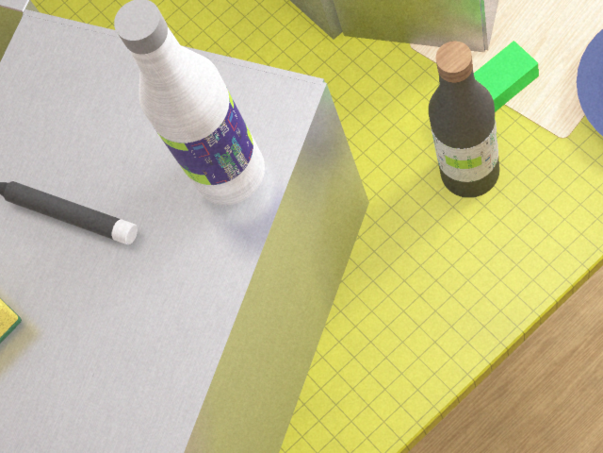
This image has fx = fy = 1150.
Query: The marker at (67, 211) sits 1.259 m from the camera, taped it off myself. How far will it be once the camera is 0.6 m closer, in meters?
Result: 0.659 m
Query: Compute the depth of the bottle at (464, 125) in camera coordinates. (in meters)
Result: 1.383 m
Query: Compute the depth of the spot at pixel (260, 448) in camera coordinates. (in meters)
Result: 1.407 m
